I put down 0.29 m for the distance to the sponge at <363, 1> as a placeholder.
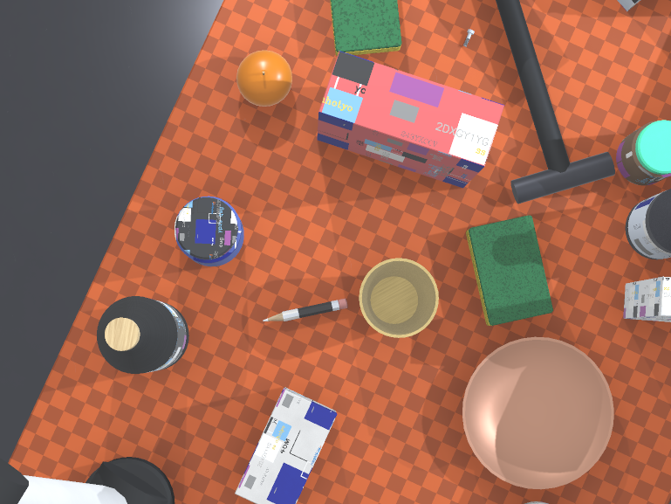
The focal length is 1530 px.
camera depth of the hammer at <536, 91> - 1.67 m.
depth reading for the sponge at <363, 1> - 1.67 m.
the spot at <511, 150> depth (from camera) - 1.69 m.
